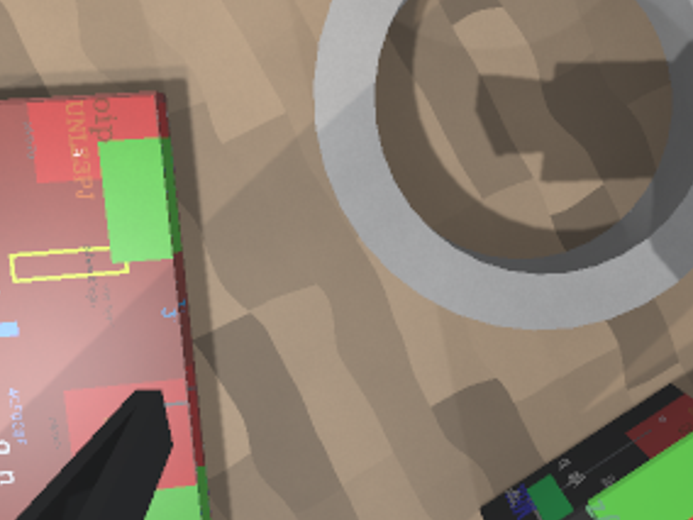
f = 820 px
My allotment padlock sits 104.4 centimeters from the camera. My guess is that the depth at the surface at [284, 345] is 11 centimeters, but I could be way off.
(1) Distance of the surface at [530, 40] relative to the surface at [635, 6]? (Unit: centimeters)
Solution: ~2.8 centimeters
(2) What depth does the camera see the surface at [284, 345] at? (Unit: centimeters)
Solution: ~20.3 centimeters
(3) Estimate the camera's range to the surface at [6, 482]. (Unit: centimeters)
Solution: ~19.4 centimeters
